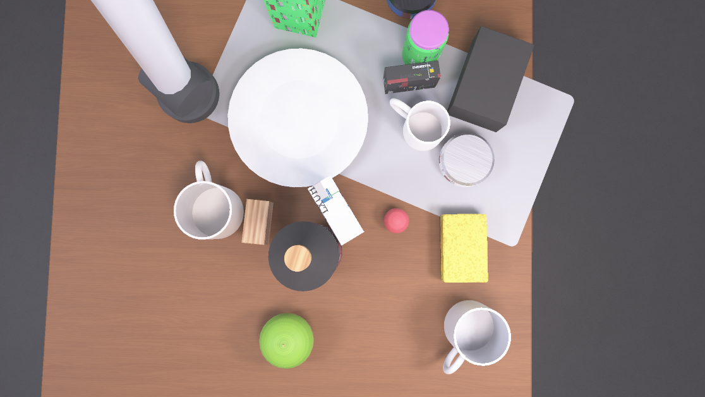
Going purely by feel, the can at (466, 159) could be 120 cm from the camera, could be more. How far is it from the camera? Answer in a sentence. Along the camera's viewing axis, the can at (466, 159) is 104 cm out.
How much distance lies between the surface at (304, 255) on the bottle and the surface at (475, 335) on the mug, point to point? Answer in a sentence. The vector from the surface at (304, 255) on the bottle to the surface at (475, 335) on the mug has a length of 41.7 cm.
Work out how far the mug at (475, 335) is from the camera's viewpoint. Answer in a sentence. The distance between the lens and the mug at (475, 335) is 105.7 cm.
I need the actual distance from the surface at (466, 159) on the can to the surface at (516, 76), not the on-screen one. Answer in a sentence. A string stretched from the surface at (466, 159) on the can to the surface at (516, 76) would measure 14.9 cm.
